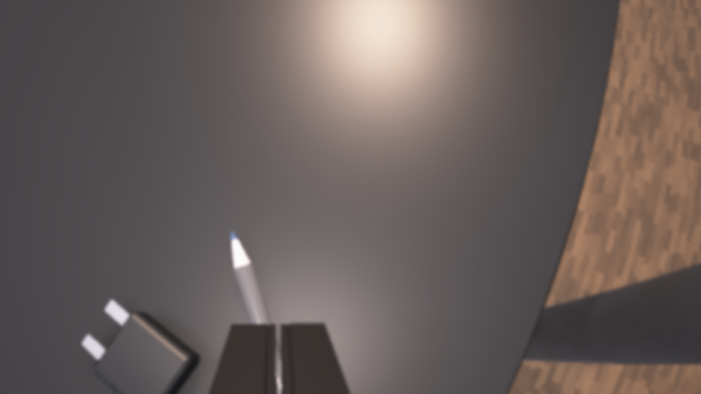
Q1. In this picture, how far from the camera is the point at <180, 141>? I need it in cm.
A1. I'd estimate 25.5 cm.

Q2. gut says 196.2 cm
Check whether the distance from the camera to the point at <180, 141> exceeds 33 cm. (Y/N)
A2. N

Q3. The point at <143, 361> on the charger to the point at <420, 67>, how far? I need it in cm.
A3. It's about 20.7 cm.

